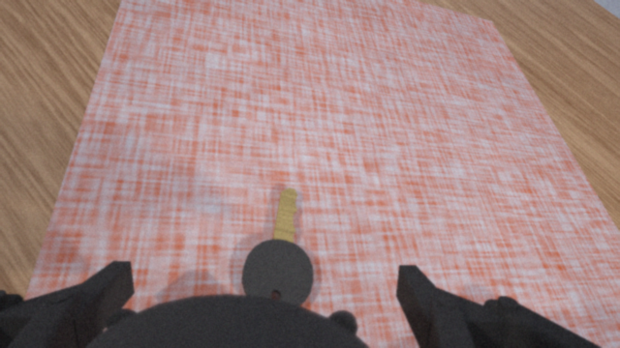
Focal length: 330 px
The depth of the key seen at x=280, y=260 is 0.129 m.
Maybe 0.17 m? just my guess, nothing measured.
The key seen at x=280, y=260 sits 0.129 m from the camera.
